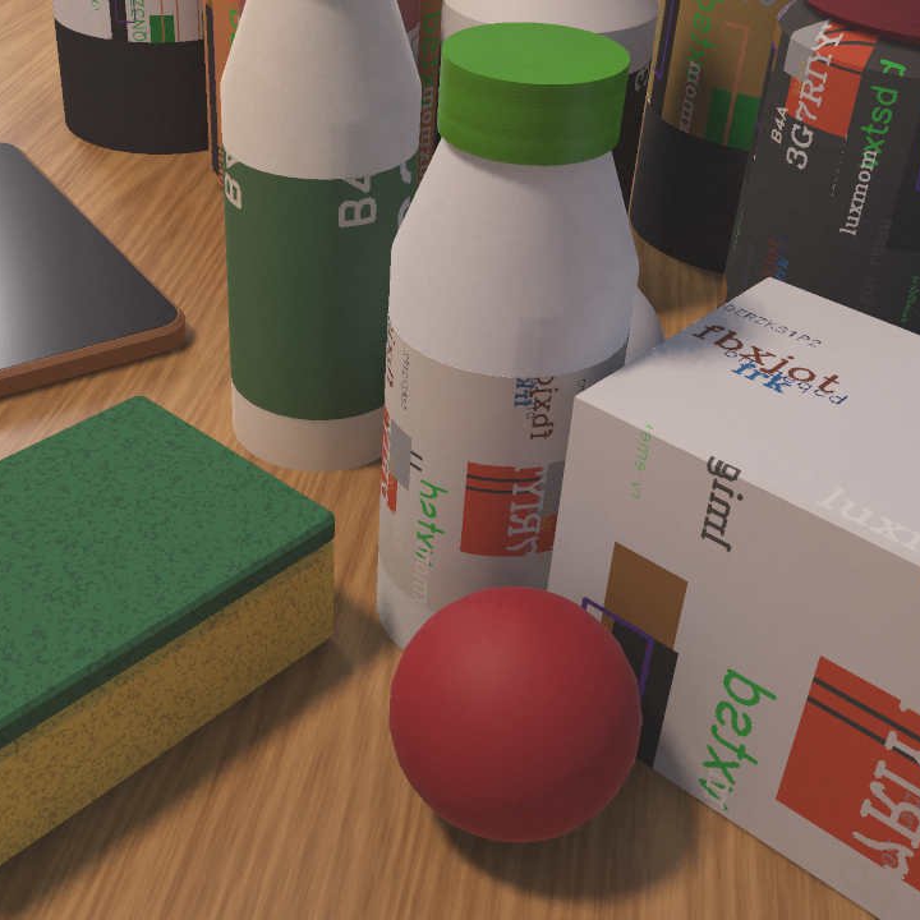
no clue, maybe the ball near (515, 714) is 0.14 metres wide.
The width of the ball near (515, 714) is 0.04 metres.
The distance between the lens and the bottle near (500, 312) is 0.22 metres.
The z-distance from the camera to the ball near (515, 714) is 0.21 metres.
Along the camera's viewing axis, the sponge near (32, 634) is 0.22 metres out.
